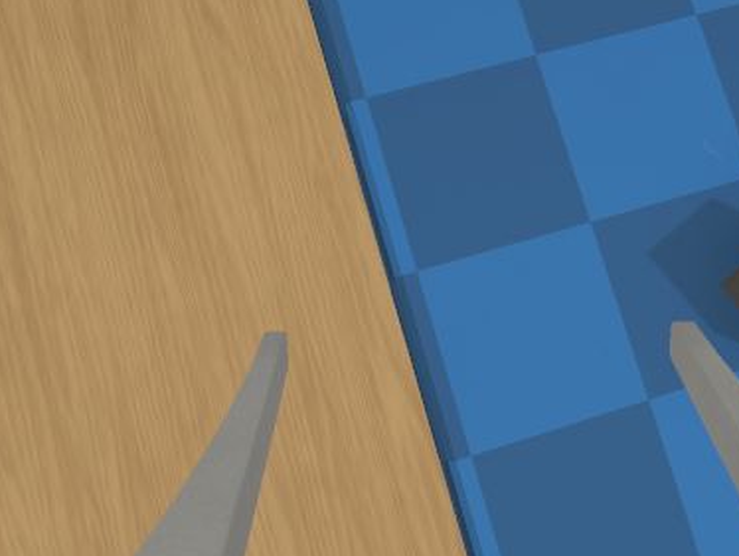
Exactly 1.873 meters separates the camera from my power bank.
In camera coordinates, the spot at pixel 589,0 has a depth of 0.286 meters.
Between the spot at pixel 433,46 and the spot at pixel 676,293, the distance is 0.104 meters.
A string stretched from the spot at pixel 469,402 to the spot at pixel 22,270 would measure 0.699 meters.
